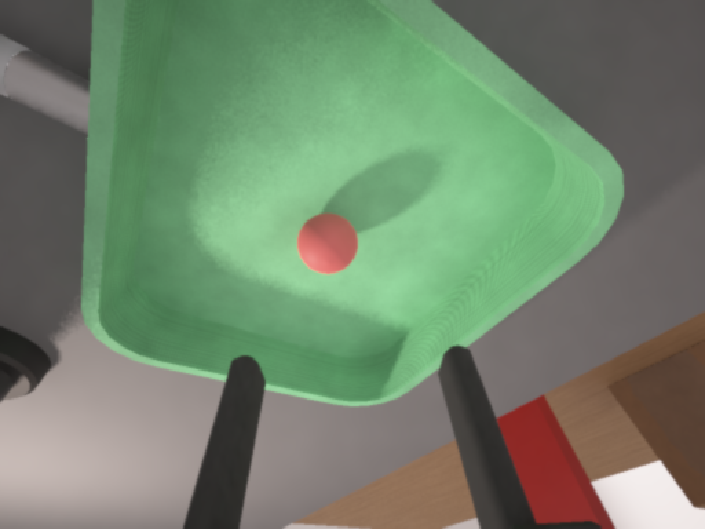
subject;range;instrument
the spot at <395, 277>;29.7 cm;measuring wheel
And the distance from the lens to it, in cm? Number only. 29.7
